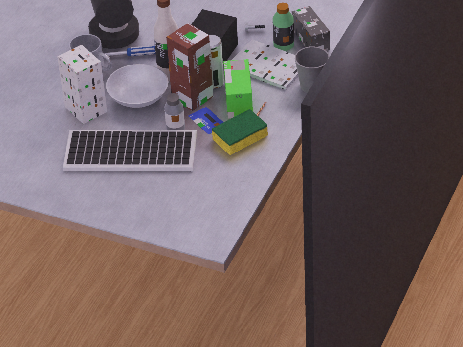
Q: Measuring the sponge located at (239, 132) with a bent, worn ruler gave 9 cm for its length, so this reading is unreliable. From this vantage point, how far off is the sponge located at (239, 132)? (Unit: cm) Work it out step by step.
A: Actual size: about 12.2 cm
Opposite edges: (217, 143), (262, 120)
Apparent size = sqrt((262 - 217)^2 + (143 - 120)^2) = 51 px
Focal length: about 1650 px
Depth = focal length * actual size / apparent size = 1650 * 12.2 / 51 = 394.7 cm
